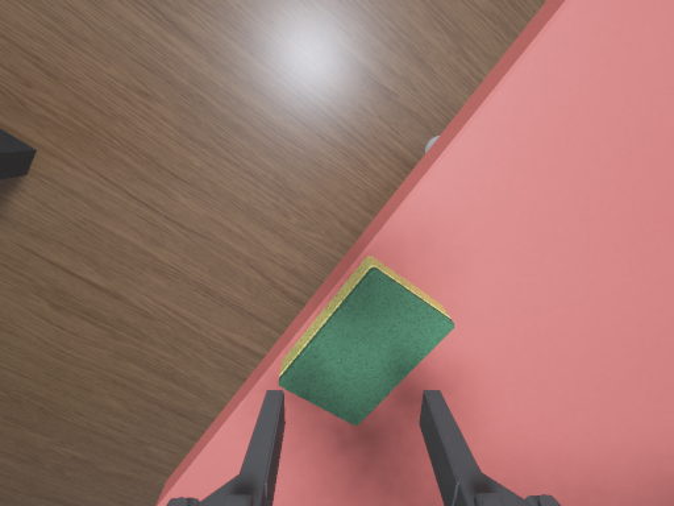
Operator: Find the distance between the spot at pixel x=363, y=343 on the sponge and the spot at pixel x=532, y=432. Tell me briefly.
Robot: Close to 18.3cm.
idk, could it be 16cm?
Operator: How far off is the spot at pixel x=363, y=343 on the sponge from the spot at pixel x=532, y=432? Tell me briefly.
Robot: It's about 18.3cm.
